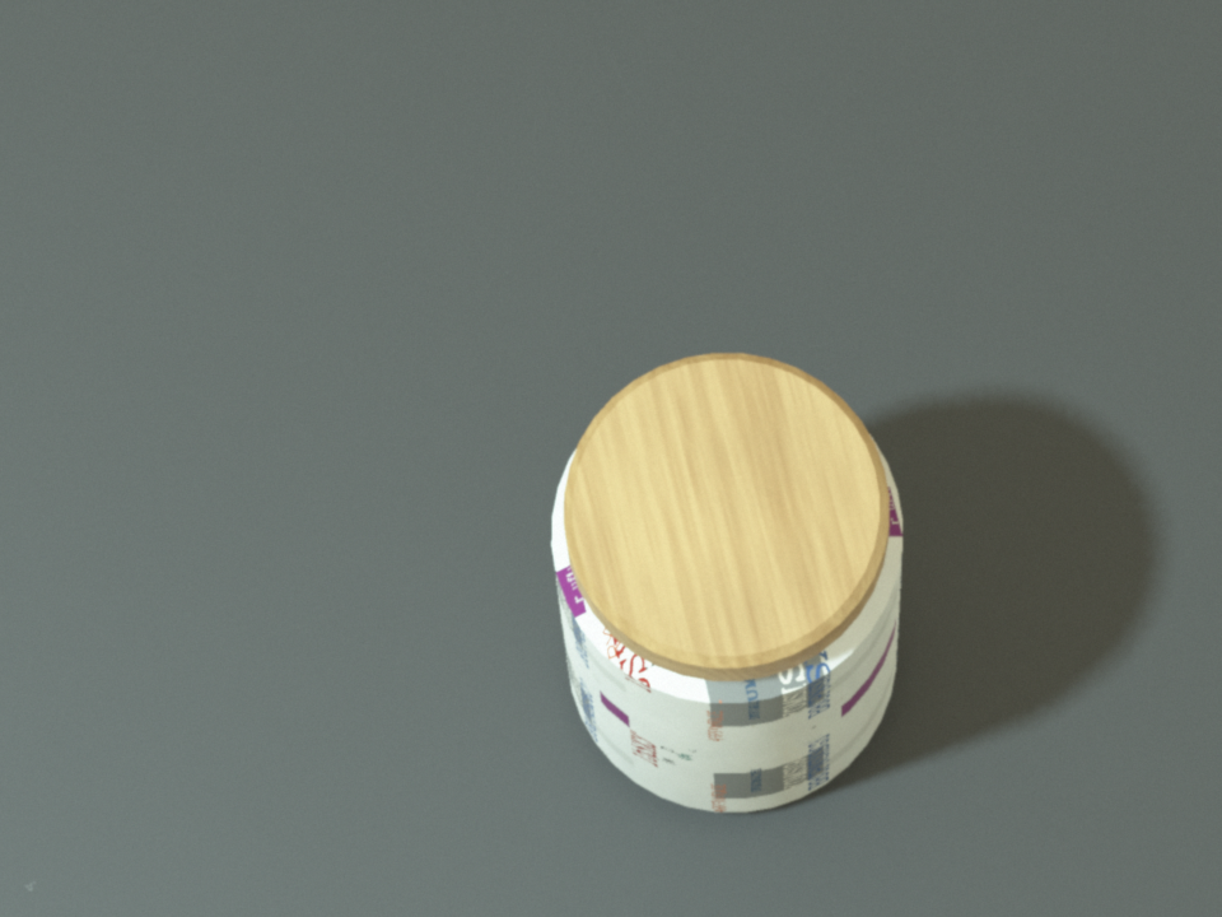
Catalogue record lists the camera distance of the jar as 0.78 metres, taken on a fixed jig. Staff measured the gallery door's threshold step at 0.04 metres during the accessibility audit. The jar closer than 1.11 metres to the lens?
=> yes
